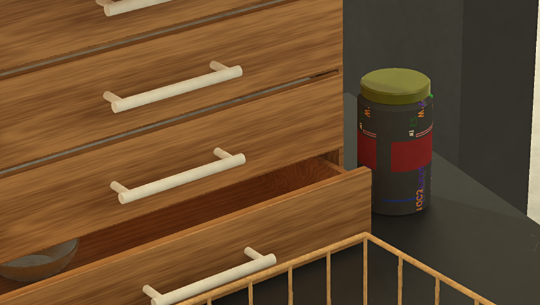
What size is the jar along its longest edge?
0.17 m.

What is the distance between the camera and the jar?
1.6 m.

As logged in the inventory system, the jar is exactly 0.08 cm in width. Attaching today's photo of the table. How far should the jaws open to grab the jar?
Roughly 0.08 m. The 0.08 cm figure must have the wrong number or unit.

